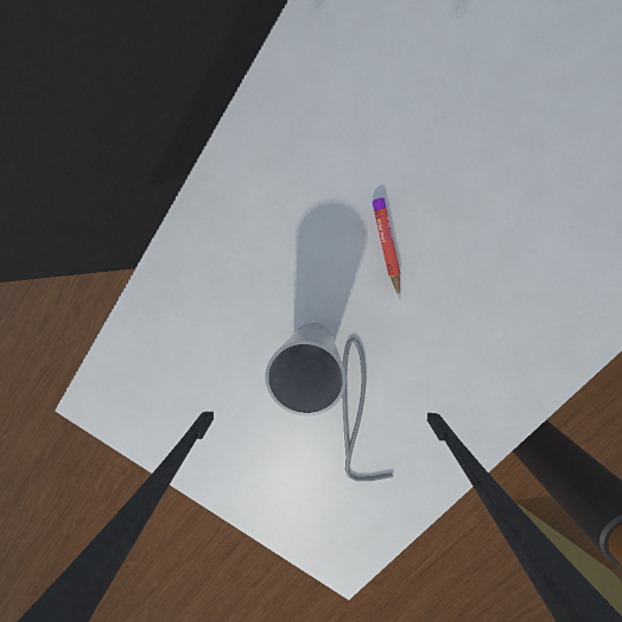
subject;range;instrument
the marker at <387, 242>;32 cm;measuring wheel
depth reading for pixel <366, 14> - 29 cm
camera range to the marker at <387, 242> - 32 cm
